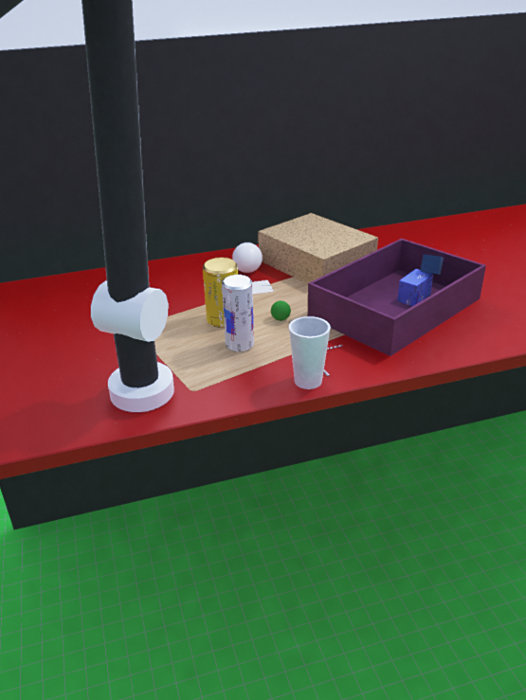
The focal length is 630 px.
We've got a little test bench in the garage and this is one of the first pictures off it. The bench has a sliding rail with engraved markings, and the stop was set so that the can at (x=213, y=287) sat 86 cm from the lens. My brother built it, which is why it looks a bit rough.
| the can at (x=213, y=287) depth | 86 cm. |
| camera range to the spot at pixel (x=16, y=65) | 96.5 cm. |
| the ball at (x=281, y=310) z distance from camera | 89.1 cm. |
